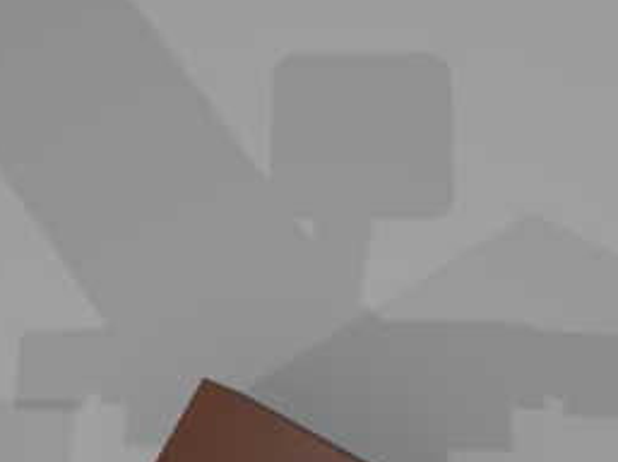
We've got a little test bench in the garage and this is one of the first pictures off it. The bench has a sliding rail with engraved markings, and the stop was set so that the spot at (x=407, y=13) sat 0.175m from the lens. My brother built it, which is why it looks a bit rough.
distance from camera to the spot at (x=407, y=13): 0.175m.
